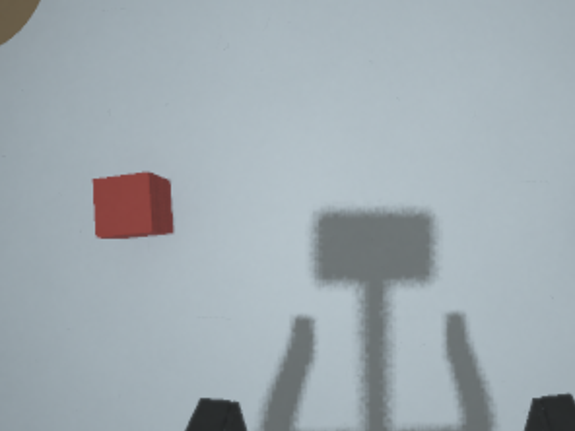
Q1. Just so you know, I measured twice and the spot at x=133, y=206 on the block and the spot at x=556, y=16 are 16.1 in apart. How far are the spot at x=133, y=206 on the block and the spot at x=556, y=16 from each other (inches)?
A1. 16.1

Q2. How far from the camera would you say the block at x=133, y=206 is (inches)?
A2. 13.8

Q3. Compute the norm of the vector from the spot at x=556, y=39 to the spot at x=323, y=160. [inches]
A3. 9.8

